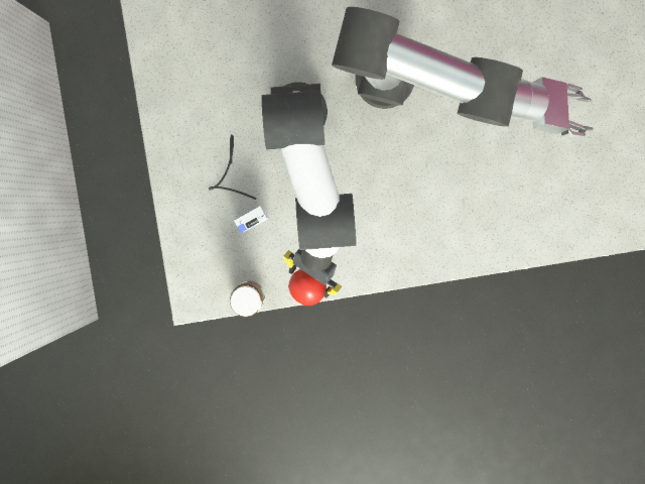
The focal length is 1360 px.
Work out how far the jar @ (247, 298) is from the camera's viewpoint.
Approximately 286 centimetres
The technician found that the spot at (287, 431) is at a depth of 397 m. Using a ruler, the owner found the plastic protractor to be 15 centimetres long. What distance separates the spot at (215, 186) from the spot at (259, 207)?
Approximately 14 centimetres
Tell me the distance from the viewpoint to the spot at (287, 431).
About 397 centimetres, going by the photo. Is 397 m a typo?
